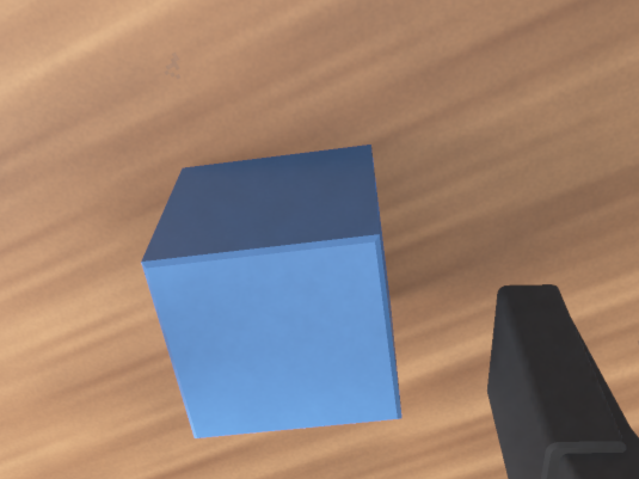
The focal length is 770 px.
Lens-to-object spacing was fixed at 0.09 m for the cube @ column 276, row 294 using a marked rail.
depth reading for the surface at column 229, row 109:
0.108 m
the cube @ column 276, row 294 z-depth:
0.09 m
